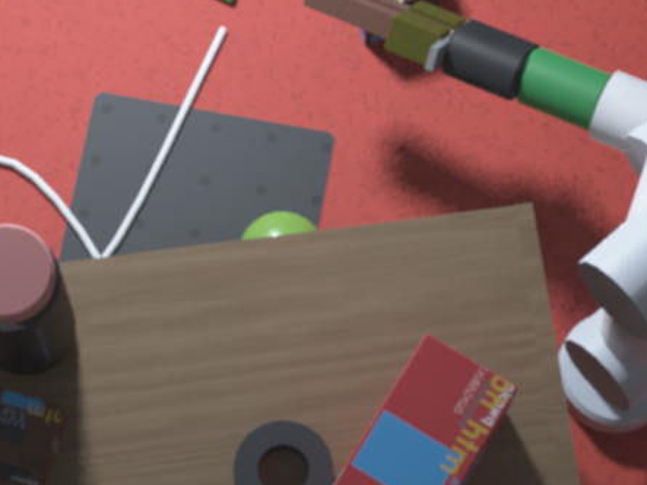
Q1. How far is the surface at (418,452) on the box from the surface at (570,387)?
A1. I'd say 0.45m.

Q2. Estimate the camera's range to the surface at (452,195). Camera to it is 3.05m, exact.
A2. 3.05m.

